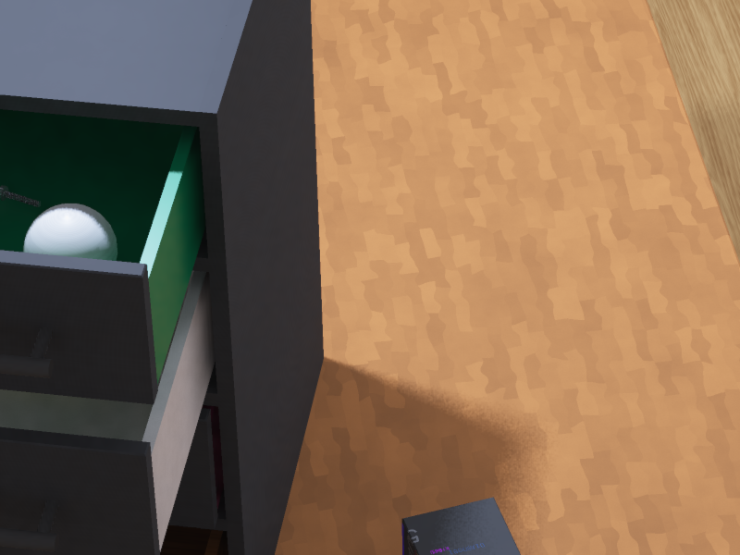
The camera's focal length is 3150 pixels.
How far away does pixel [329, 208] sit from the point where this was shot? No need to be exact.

Approx. 2.5 m

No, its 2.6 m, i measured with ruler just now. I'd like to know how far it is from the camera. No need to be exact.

2.6 m

